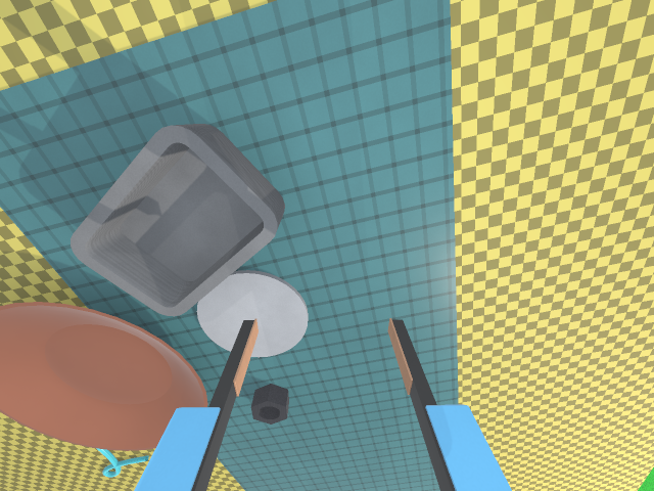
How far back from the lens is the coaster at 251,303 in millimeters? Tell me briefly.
The range from the camera to the coaster at 251,303 is 196 mm.

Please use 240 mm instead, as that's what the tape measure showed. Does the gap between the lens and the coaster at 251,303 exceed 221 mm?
Yes.

